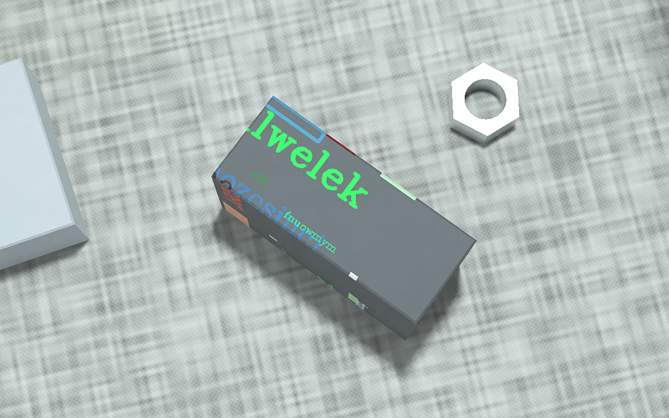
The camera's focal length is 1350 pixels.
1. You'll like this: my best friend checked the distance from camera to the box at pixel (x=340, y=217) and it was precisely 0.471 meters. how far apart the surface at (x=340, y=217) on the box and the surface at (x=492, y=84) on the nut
0.1 meters.
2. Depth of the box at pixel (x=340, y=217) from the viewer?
0.471 meters.
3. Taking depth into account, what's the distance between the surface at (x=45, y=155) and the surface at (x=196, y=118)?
0.067 meters.
